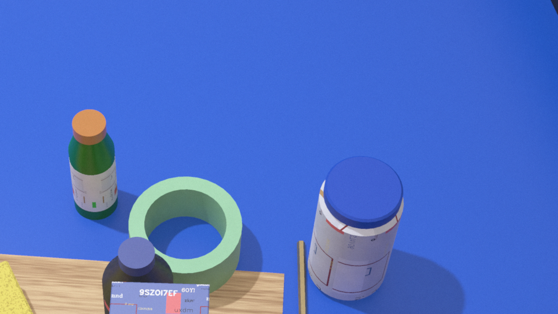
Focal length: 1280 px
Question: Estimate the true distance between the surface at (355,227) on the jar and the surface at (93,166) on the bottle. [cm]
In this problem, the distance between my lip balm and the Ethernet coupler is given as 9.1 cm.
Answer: Approx. 24.8 cm.

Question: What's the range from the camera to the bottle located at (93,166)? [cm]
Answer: Approx. 116 cm.

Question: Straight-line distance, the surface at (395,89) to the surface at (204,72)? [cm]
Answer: Approx. 20.2 cm.

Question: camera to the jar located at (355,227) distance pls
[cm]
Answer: Approx. 109.8 cm.

